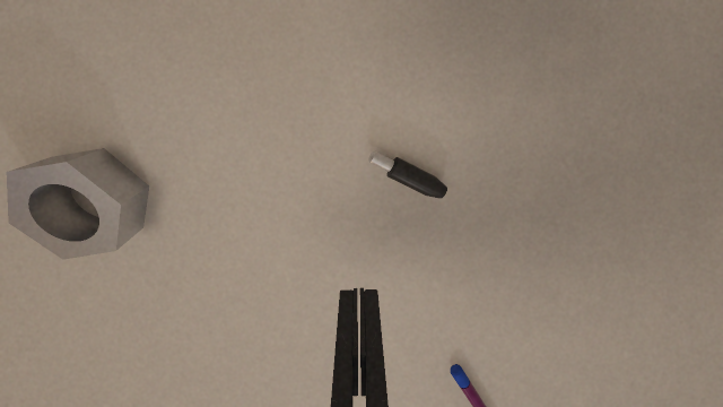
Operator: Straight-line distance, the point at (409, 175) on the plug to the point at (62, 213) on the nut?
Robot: Roughly 14.8 cm.
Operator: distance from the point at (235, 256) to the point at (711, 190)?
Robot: Roughly 24.1 cm.
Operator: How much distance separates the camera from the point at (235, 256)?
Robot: Roughly 15.9 cm.
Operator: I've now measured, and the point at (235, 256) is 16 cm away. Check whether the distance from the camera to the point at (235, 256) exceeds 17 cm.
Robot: No.
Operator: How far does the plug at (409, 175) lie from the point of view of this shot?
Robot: Roughly 13.8 cm.
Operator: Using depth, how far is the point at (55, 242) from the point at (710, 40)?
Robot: Roughly 28 cm.
